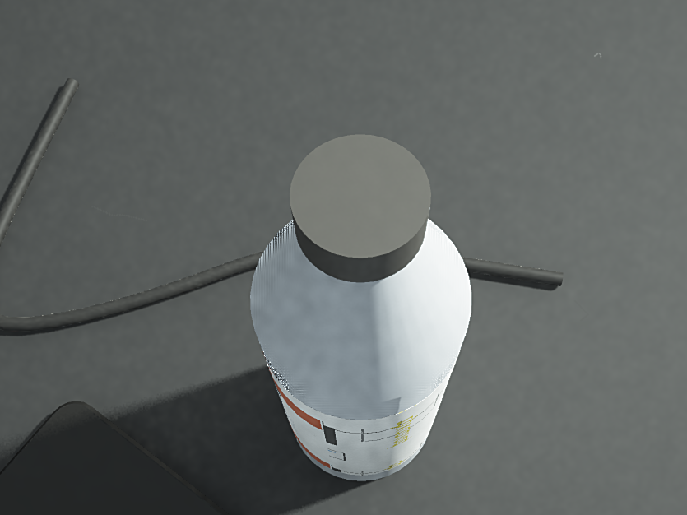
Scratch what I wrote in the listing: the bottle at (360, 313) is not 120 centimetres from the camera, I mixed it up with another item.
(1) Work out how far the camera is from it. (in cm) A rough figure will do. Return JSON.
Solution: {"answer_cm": 18}
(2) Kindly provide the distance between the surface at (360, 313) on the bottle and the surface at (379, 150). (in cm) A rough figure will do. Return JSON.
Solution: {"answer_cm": 4}
